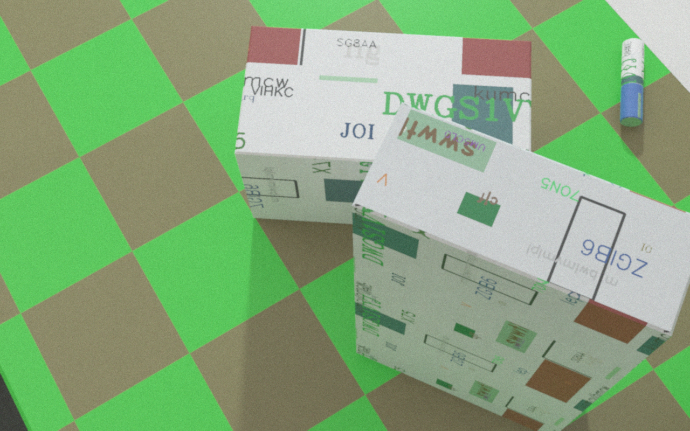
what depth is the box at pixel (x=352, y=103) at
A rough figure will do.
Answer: approx. 39 centimetres
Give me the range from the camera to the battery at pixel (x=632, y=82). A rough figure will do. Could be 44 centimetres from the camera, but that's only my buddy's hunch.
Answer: approx. 47 centimetres
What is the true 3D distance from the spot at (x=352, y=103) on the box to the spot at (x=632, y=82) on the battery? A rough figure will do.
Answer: approx. 15 centimetres
